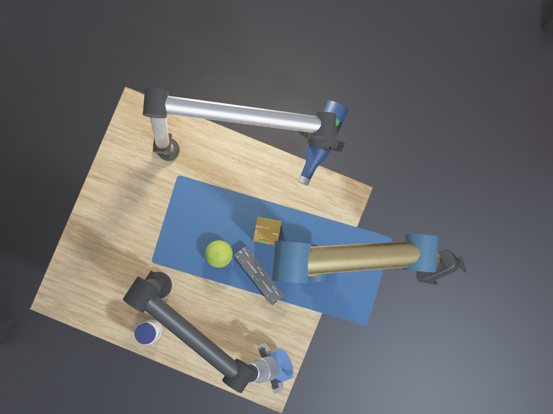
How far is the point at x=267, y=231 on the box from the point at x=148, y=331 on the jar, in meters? Roughly 0.45 metres in a straight line.
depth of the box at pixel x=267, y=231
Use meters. 2.54 metres or so.
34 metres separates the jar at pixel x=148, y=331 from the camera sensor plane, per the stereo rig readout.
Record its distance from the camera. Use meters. It looks closer to 2.49 metres, so I'd double-check that 34 metres.
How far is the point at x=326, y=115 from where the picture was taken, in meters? It's about 2 metres away.
